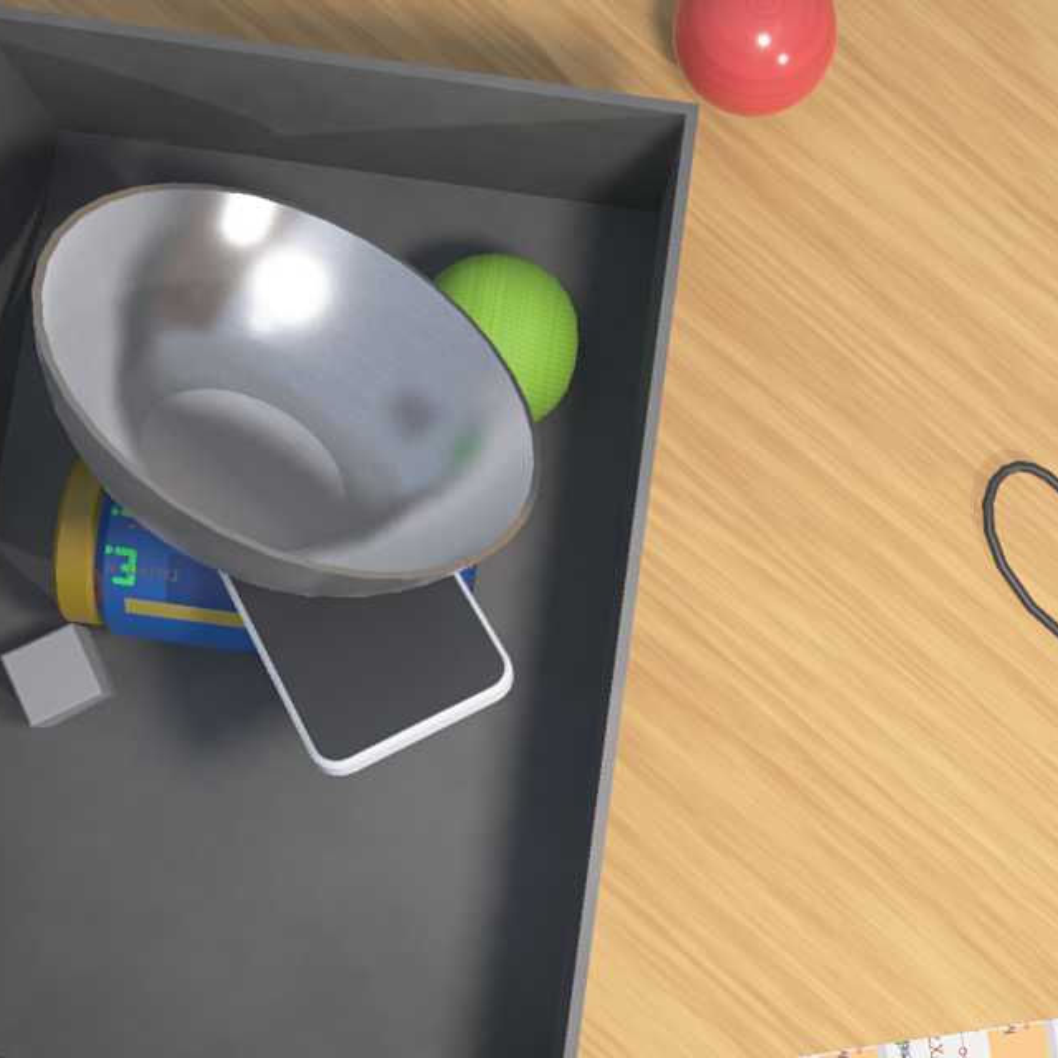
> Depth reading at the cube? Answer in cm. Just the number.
68.4
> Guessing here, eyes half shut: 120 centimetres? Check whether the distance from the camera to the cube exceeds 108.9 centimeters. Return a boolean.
False
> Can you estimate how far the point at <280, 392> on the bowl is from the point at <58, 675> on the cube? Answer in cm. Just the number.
14.4
